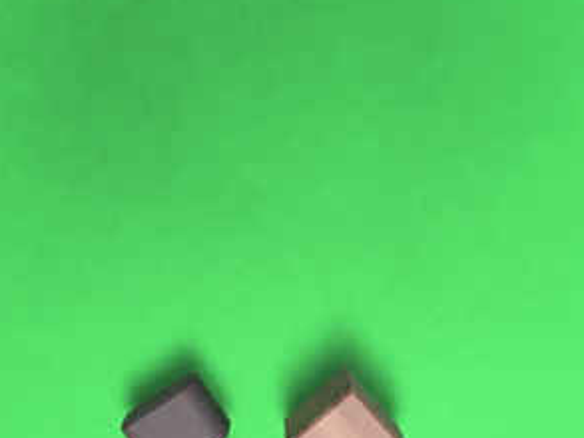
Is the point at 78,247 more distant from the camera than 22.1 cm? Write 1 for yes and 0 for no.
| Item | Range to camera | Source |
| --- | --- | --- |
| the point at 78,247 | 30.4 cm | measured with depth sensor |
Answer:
1
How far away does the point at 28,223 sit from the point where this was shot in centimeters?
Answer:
It's 30.3 cm away.
